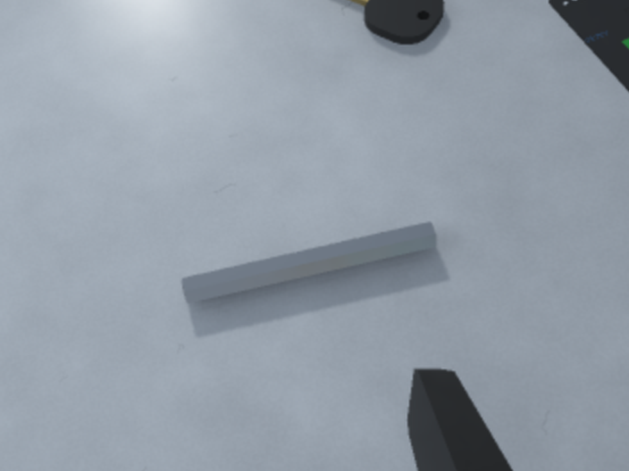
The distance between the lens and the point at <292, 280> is 20 cm.
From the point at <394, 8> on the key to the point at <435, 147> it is 5.4 cm.
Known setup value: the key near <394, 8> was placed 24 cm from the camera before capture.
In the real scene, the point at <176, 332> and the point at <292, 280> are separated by 3.4 cm, point to point.
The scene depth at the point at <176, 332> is 19 cm.
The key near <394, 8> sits 24 cm from the camera.
